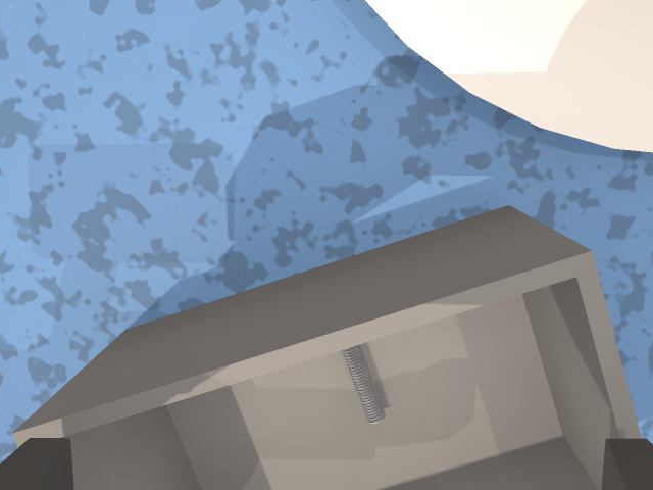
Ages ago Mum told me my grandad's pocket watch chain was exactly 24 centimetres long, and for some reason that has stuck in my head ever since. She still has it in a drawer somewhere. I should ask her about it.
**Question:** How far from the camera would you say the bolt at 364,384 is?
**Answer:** About 18.6 centimetres

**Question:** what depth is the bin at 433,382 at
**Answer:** About 19.2 centimetres

